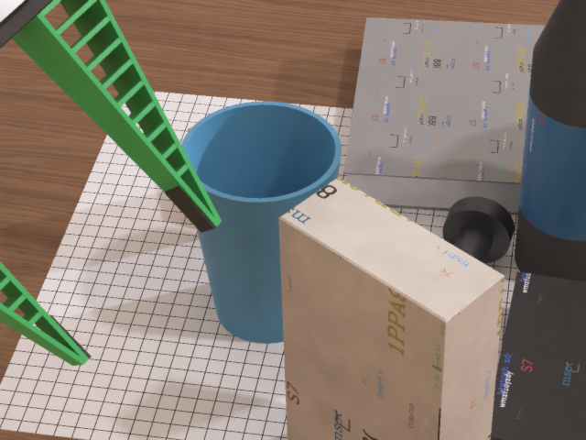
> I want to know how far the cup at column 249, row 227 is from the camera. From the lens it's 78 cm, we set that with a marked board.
78 cm from the camera.
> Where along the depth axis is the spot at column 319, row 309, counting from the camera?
Depth: 69.9 cm.
